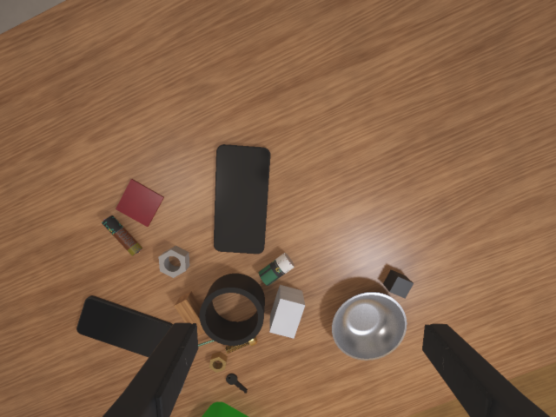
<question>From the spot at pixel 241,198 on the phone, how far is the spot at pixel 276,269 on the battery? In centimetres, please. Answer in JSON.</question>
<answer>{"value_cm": 11.7}</answer>
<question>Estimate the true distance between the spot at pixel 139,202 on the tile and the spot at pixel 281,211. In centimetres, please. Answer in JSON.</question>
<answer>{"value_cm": 20.9}</answer>
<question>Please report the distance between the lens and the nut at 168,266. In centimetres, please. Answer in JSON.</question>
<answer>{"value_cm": 43.3}</answer>
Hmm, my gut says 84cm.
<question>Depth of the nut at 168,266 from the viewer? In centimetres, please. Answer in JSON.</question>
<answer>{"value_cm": 43.3}</answer>
